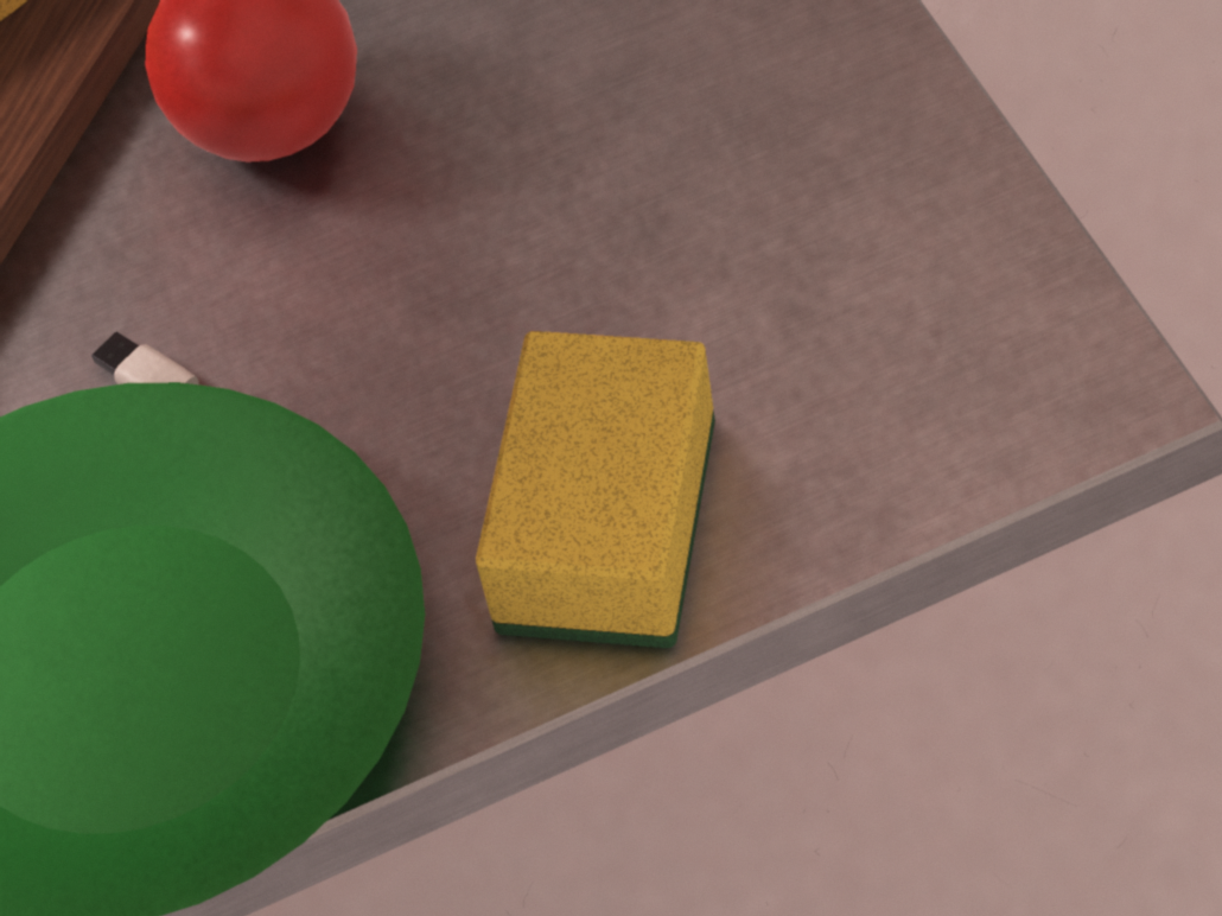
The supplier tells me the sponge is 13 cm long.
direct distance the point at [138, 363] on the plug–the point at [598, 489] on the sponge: 24.6 cm
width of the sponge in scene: 8.9 cm
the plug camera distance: 134.6 cm
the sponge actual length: 13 cm
